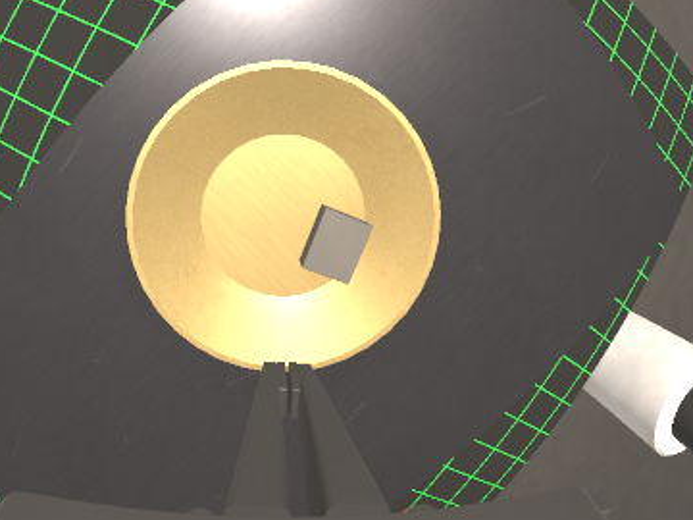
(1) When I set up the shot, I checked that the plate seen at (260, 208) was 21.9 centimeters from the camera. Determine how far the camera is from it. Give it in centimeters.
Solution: 21.9 cm.
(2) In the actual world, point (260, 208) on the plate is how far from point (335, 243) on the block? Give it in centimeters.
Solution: 4 cm.
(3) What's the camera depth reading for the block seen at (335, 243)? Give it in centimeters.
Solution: 21.2 cm.
